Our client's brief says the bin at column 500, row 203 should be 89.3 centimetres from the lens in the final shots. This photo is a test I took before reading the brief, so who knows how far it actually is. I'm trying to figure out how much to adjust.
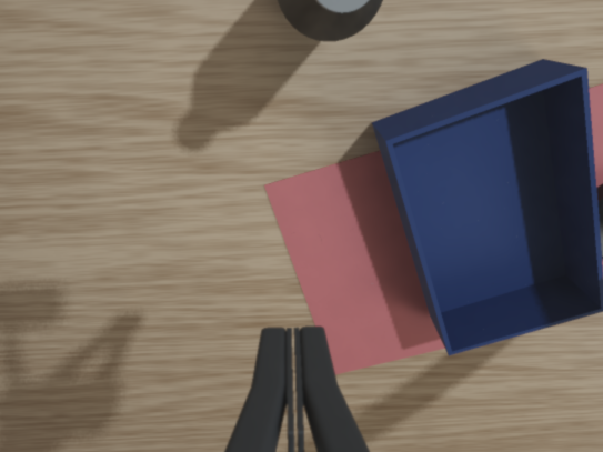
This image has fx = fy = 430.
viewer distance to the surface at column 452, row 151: 42 centimetres
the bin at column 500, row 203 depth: 44.7 centimetres
